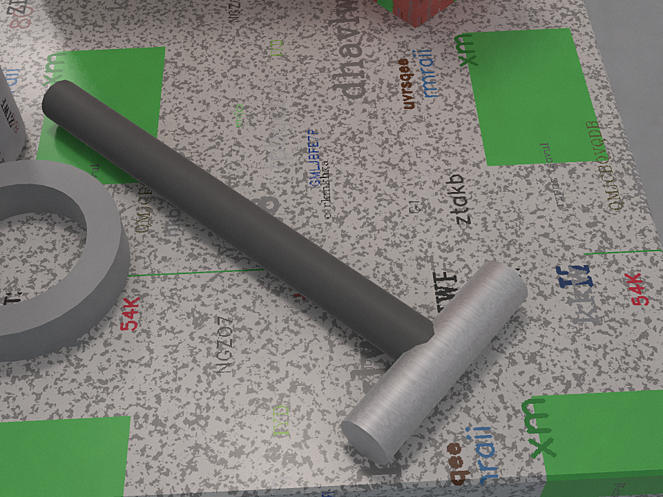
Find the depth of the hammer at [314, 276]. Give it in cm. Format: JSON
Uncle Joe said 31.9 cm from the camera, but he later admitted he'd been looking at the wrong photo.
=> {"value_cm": 44.4}
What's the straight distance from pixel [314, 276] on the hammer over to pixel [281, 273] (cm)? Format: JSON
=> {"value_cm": 2}
